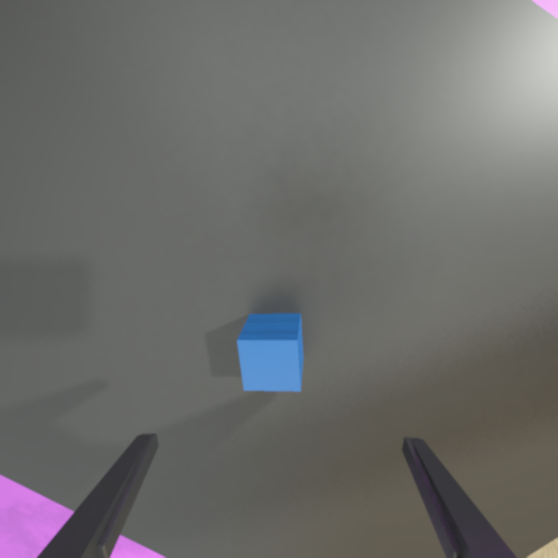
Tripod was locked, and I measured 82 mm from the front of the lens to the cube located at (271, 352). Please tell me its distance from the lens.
82 mm
